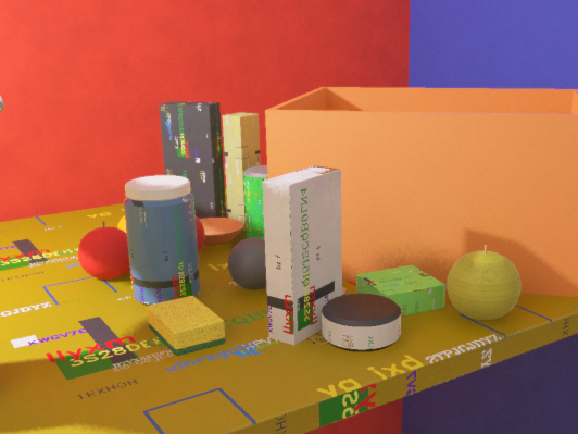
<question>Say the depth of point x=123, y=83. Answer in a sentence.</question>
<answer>It's about 1347 millimeters away.</answer>
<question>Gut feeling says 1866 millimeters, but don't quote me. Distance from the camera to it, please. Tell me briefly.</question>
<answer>1347 millimeters.</answer>
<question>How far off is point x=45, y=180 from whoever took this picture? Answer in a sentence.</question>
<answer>Point x=45, y=180 sits about 1313 millimeters away.</answer>
